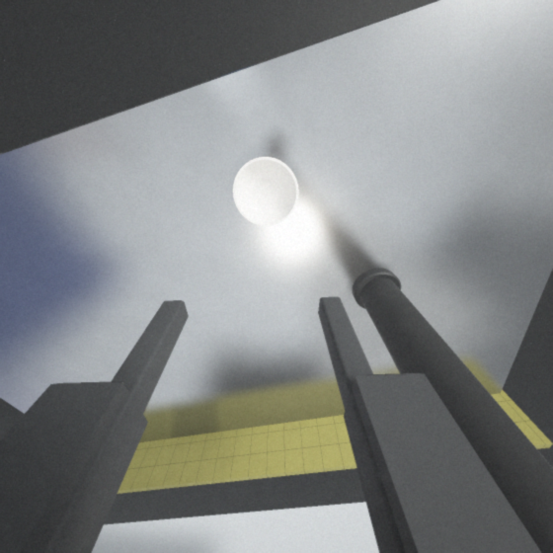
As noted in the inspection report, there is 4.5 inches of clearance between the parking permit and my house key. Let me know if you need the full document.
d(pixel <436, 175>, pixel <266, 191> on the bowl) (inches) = 10.6
